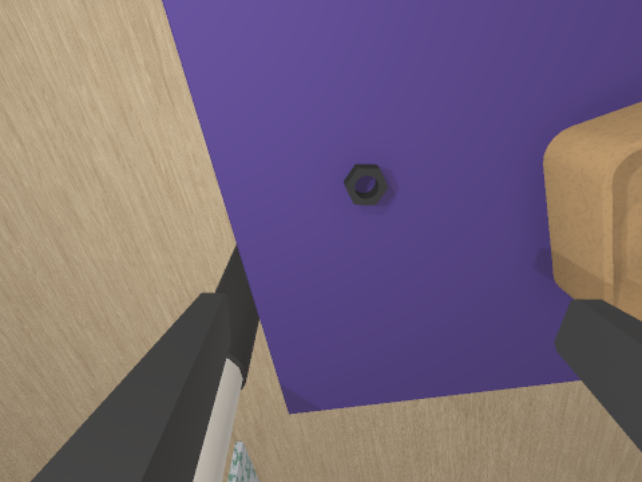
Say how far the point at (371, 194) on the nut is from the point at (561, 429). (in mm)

About 2208 mm.

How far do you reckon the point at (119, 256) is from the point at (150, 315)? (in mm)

About 309 mm.

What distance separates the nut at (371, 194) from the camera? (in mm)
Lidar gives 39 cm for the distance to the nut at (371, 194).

390 mm.

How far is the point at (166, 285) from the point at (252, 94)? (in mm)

About 1406 mm.

